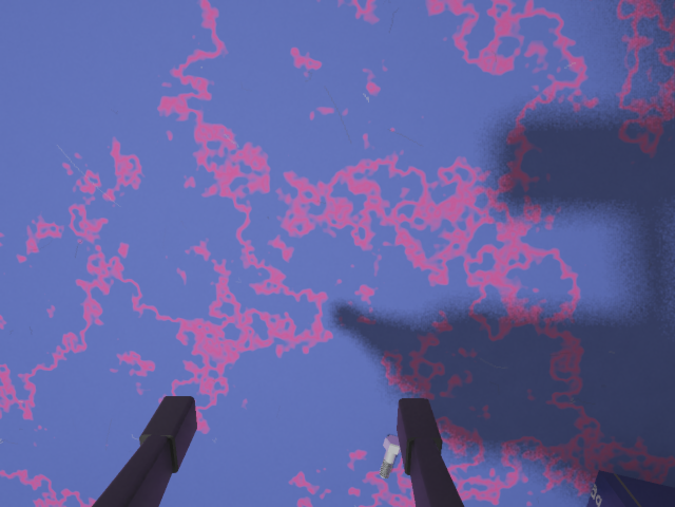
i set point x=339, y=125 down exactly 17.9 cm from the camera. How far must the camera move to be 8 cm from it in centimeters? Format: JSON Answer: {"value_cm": 9.9}
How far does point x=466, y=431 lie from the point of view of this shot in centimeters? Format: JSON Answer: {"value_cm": 19.5}
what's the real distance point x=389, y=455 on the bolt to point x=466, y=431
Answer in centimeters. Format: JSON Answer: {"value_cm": 3.6}
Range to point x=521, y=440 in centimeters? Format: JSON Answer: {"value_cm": 19.3}
